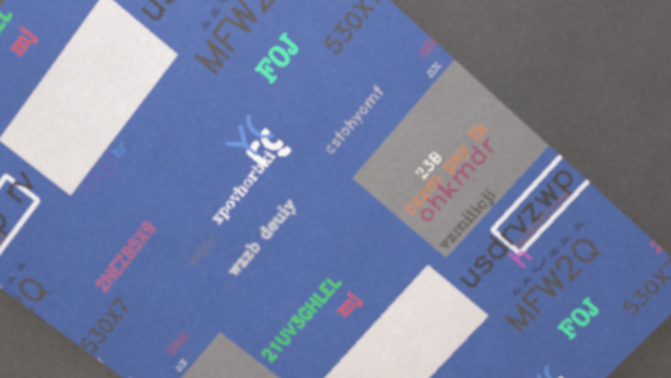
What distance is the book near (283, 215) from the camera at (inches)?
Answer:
8.4 inches
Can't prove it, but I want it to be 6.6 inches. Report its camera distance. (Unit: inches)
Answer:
8.4 inches
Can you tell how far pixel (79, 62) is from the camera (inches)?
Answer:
8.2 inches
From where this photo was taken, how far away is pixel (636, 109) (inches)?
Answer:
8.2 inches
